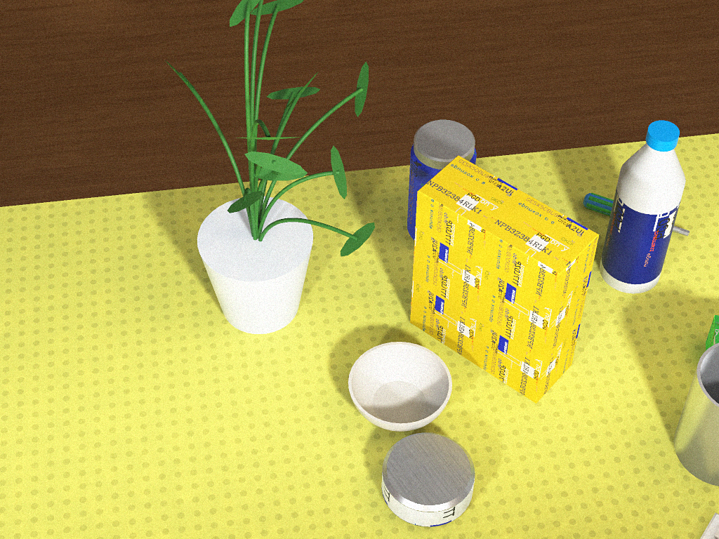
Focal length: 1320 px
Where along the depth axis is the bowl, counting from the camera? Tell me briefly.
4.3 ft from the camera.
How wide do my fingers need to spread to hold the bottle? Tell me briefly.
About 0.2 ft across.
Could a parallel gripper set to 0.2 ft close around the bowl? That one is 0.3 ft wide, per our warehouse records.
no
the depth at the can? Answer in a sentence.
That's 3.6 ft.
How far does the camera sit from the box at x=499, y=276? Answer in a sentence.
That's 3.7 ft.
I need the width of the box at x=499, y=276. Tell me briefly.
0.5 ft
